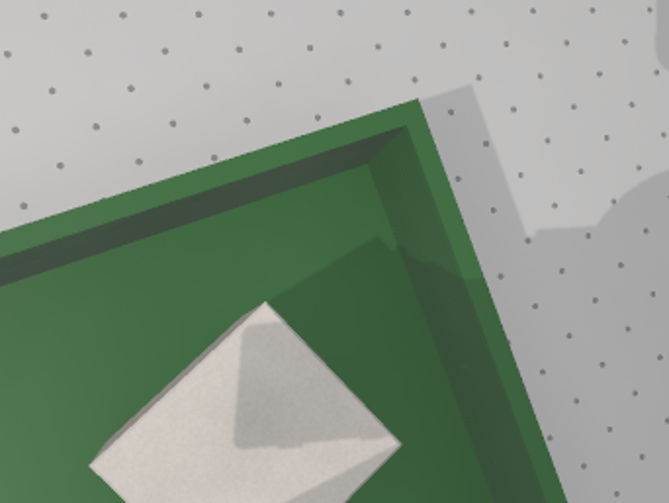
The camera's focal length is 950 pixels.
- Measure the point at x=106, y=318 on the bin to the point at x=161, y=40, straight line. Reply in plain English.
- Somewhere around 8.3 centimeters.
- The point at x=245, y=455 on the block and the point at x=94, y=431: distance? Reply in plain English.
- Close to 8 centimeters.
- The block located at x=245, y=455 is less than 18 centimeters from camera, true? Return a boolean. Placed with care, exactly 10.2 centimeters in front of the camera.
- True
